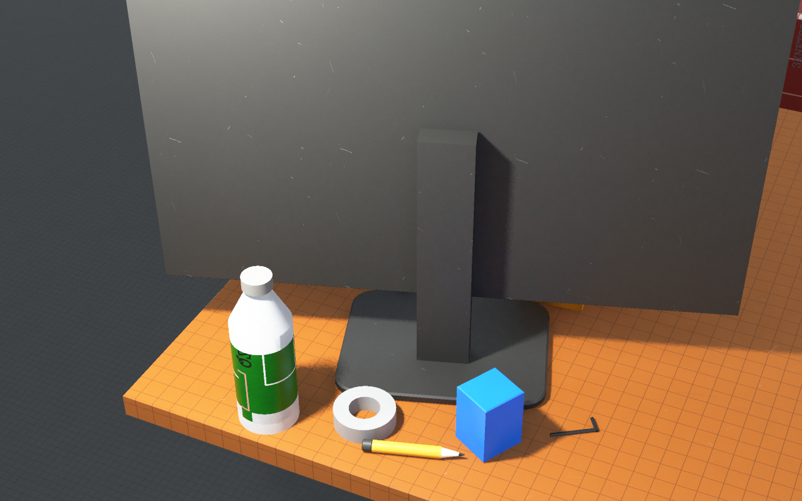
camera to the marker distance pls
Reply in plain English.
Somewhere near 123.9 centimetres.
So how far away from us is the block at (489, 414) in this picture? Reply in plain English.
Approximately 120.2 centimetres.
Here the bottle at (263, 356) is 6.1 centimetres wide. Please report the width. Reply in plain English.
According to the information above, 6.1 centimetres.
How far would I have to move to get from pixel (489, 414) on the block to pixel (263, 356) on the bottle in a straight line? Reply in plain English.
It comes to 22.1 centimetres.
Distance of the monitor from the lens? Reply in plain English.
The camera is 118.9 centimetres from the monitor.
